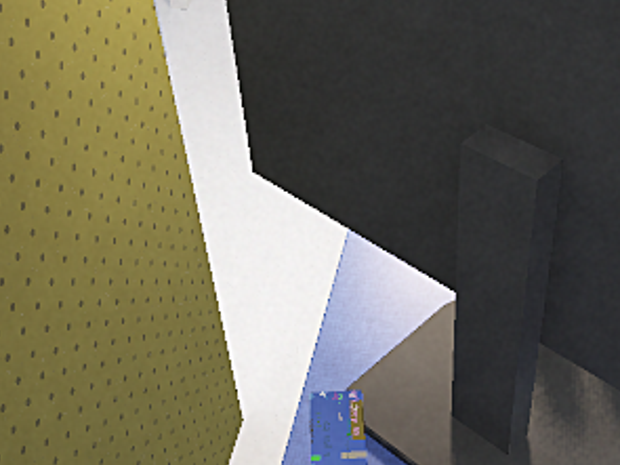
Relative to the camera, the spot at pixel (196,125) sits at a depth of 235.1 centimeters.
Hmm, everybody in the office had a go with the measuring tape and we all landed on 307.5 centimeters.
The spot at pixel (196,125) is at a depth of 307.5 centimeters.
